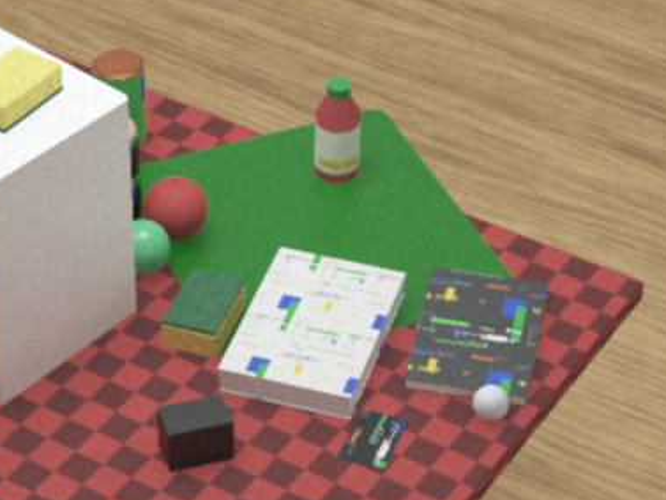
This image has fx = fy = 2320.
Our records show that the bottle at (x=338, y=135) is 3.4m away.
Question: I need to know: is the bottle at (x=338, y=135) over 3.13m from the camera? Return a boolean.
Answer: true

